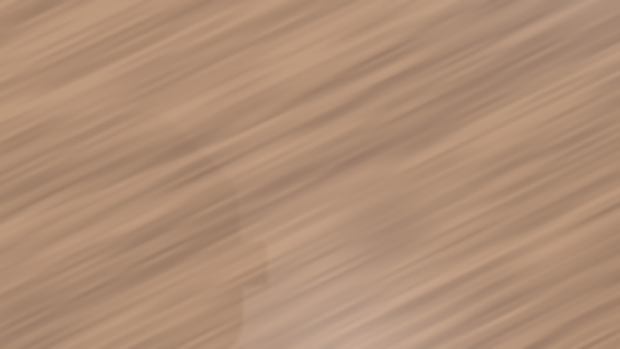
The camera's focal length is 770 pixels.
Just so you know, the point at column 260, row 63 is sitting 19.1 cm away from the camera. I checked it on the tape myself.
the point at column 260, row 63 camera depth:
19.1 cm
